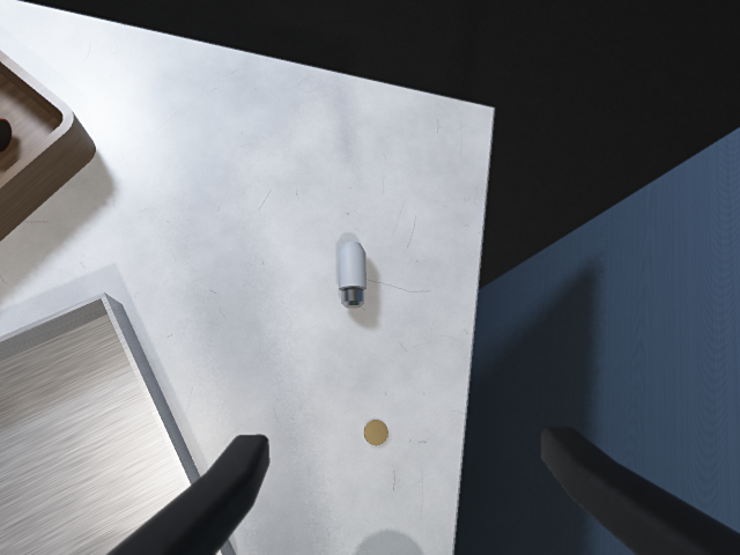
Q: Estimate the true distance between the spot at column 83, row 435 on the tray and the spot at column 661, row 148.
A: Approx. 1.693 metres.
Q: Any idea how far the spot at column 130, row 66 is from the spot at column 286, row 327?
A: Approx. 0.252 metres.
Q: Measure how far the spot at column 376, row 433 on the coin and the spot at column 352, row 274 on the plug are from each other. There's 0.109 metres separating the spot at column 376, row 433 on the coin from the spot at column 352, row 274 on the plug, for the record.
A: 0.109 metres.
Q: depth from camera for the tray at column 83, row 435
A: Approx. 0.332 metres.
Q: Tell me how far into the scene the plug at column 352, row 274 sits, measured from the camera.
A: Approx. 0.367 metres.
